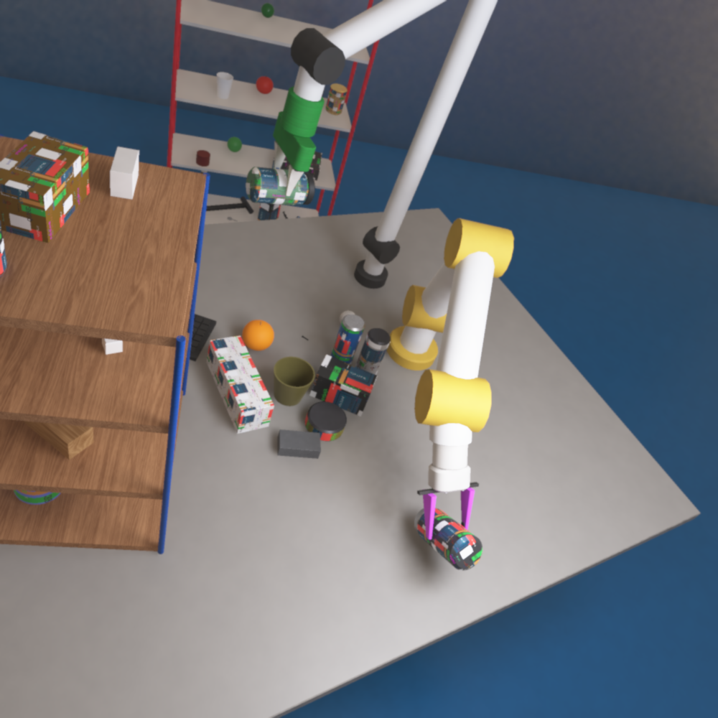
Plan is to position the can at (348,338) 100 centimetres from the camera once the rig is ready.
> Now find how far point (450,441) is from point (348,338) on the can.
42 centimetres
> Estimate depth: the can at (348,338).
142.7 centimetres
